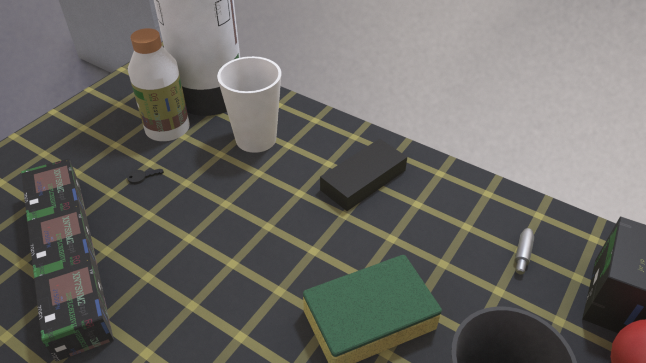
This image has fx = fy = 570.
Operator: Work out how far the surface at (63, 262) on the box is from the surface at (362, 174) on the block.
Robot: 301 mm
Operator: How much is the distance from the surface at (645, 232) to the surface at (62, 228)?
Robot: 524 mm
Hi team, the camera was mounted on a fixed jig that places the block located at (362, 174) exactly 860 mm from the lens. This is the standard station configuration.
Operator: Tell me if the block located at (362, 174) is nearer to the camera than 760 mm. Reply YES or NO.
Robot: NO
